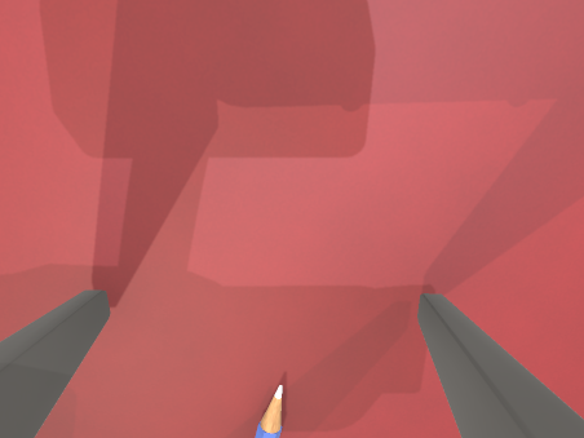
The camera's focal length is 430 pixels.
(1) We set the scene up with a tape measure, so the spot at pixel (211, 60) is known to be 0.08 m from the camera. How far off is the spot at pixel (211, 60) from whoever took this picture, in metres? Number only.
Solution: 0.08
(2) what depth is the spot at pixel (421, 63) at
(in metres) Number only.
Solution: 0.081
